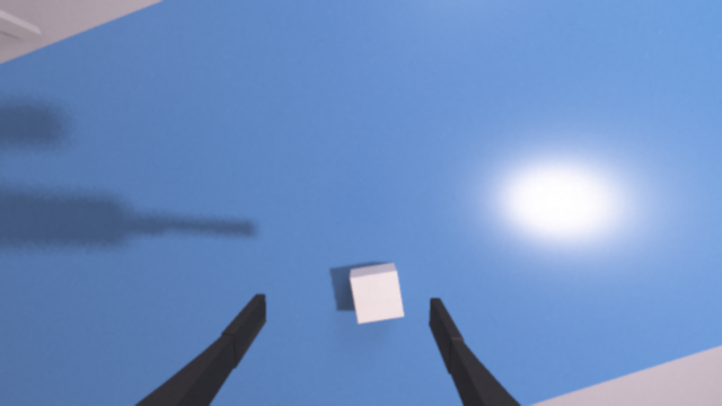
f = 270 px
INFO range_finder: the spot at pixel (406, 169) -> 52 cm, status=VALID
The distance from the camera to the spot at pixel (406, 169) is 52 cm.
